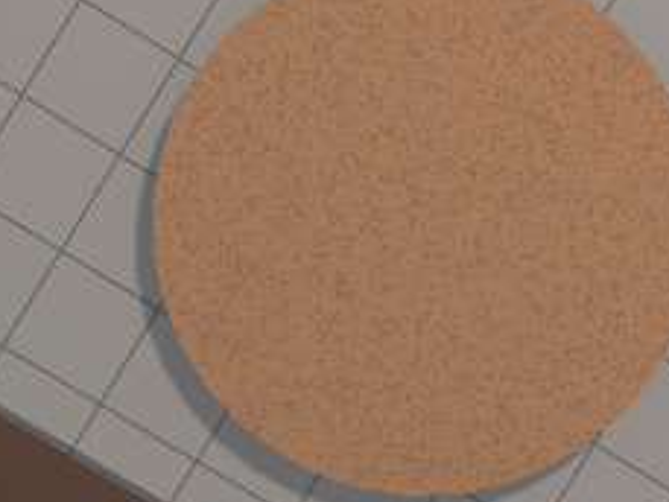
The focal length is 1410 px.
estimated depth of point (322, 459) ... 22.8 centimetres
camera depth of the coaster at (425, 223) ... 22.5 centimetres
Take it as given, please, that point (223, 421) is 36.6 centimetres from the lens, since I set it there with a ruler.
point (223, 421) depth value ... 36.6 centimetres
